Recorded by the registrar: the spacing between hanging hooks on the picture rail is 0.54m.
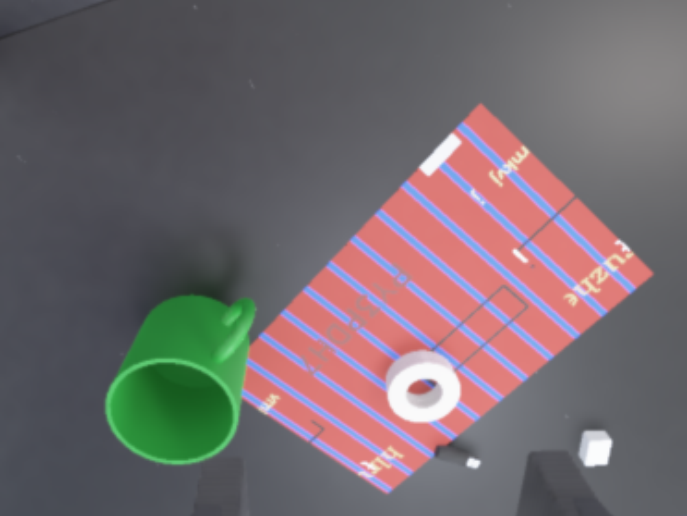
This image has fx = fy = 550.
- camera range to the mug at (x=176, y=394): 0.45m.
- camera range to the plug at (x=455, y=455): 0.51m.
